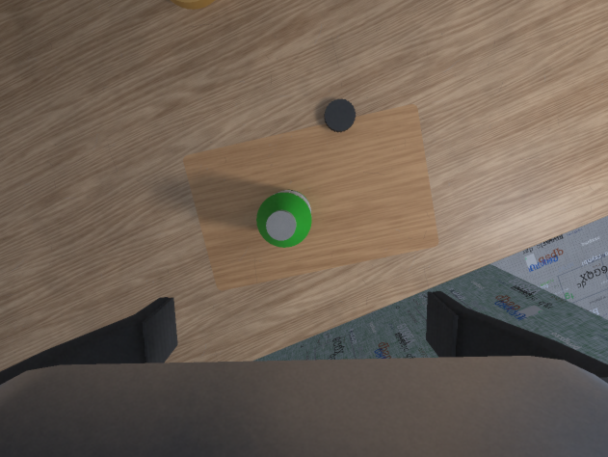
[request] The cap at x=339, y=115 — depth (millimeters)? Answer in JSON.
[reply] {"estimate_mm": 432}
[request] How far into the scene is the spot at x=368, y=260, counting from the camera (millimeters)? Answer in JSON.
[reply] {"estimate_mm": 475}
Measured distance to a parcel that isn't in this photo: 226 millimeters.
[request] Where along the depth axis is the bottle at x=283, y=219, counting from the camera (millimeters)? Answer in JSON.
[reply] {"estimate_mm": 327}
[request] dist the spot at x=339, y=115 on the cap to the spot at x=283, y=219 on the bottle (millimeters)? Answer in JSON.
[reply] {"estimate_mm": 188}
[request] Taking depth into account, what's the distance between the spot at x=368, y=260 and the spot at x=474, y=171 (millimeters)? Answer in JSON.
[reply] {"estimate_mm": 192}
